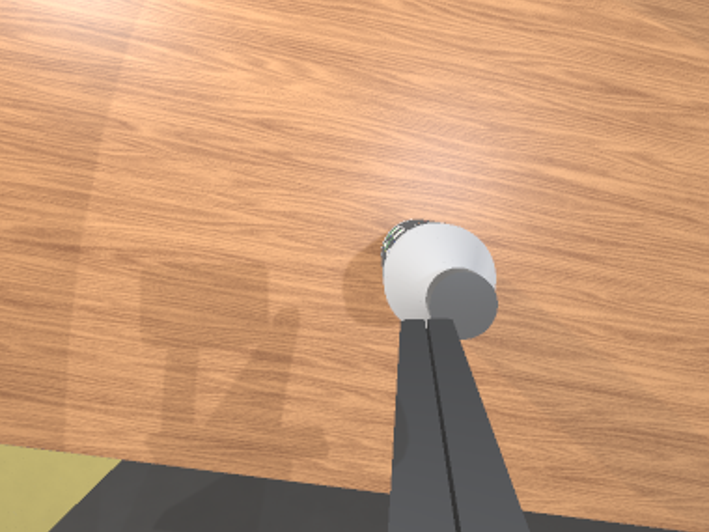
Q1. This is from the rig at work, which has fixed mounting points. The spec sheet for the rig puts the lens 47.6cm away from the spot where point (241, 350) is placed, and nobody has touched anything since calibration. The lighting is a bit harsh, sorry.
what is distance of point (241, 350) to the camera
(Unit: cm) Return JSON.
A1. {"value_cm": 47.6}

